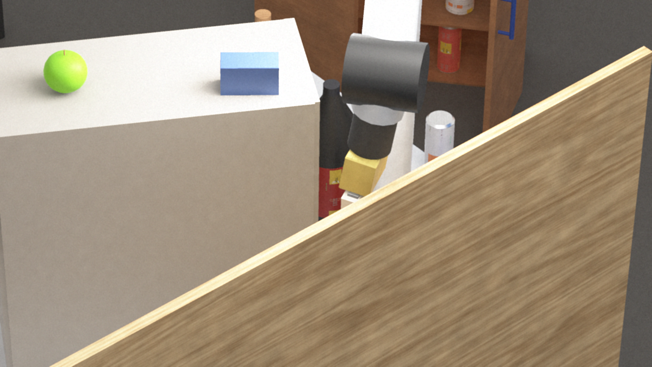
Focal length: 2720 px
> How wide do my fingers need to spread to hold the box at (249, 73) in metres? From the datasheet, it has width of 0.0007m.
0.0007m can't be right. It looks like about 0.09m.
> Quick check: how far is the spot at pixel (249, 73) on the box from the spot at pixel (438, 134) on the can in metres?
approximately 0.71m
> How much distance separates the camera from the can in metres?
approximately 5.01m
